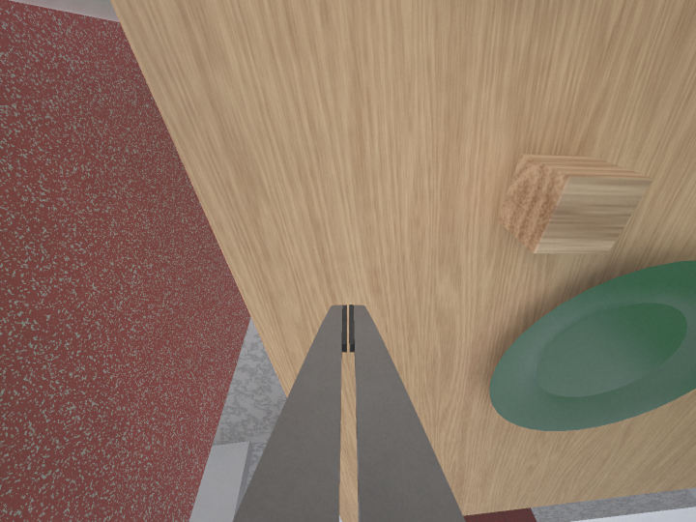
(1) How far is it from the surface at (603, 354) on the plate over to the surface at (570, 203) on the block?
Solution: 0.216 metres
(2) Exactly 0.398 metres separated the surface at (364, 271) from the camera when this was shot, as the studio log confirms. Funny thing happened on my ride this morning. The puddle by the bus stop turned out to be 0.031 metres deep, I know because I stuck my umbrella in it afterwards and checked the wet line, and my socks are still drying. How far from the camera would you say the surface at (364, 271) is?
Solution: 0.398 metres
